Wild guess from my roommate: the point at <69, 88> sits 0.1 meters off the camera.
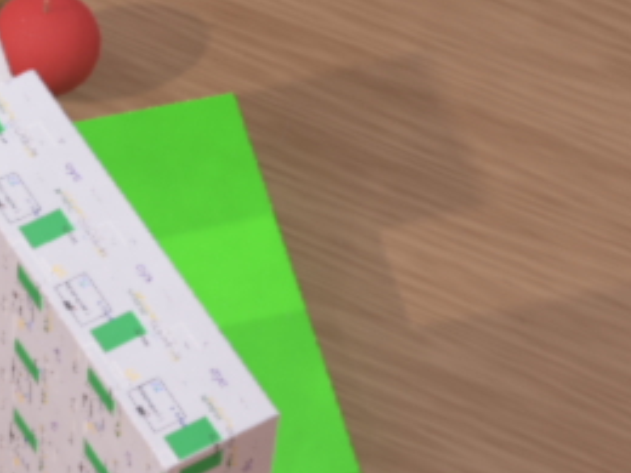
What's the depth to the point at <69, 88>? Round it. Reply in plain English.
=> The point at <69, 88> sits 2 meters from the camera.
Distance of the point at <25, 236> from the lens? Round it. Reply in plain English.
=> Measured from the camera, the point at <25, 236> is 1.6 meters away.
